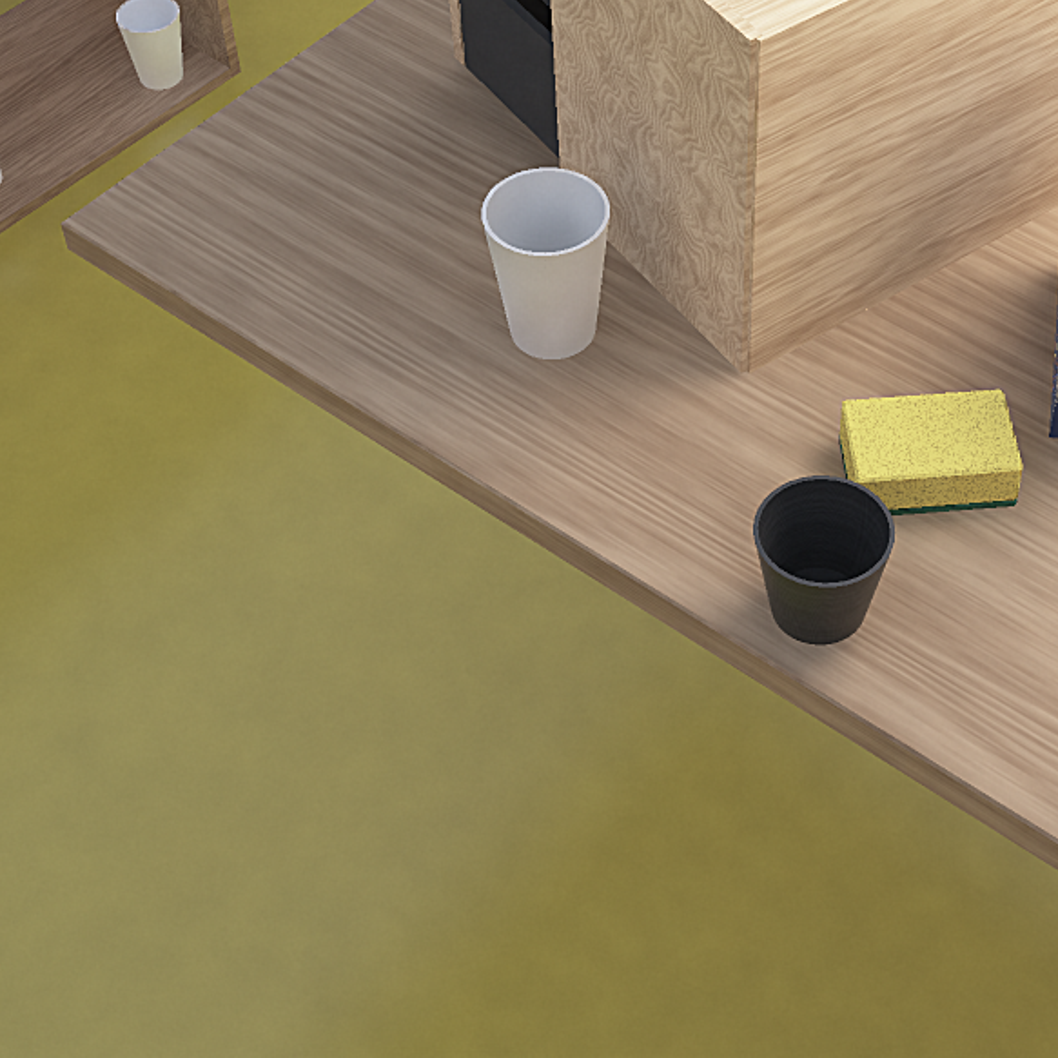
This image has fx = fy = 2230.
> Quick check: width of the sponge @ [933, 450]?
~0.08 meters
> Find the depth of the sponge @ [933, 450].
~1.45 meters
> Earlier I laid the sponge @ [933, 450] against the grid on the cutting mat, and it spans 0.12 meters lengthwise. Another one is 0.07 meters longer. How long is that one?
0.19 meters
